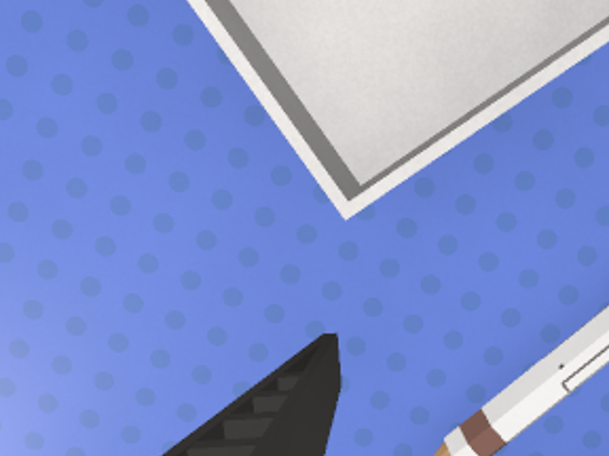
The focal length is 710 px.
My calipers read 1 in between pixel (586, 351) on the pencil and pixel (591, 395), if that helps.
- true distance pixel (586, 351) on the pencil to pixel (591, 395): 1 in
